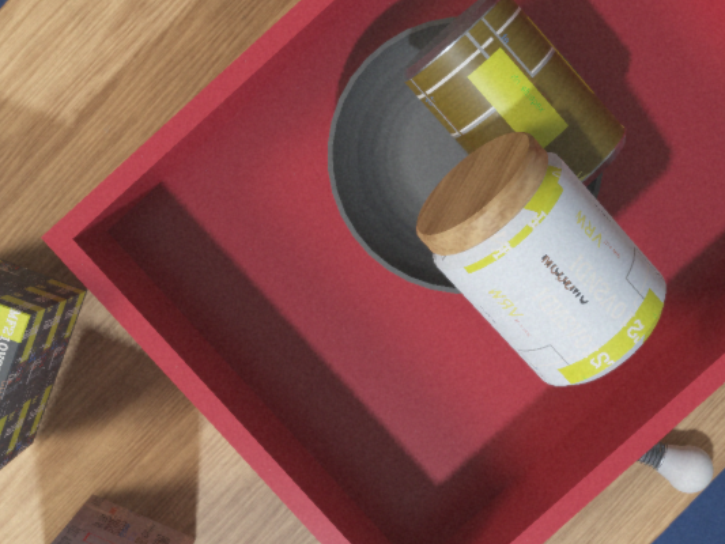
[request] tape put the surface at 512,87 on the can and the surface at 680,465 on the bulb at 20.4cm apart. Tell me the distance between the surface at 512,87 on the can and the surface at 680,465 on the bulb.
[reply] 20.4cm.
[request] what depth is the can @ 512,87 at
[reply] 68cm.
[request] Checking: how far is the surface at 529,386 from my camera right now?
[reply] 77.5cm.
